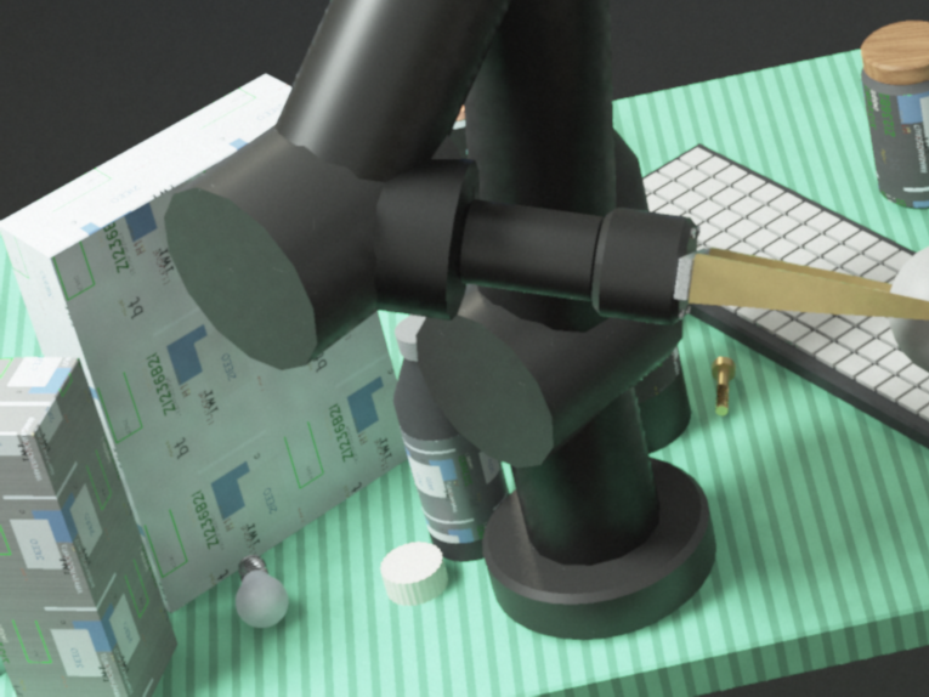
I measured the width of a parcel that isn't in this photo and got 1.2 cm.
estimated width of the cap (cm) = 4
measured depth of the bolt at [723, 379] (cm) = 193
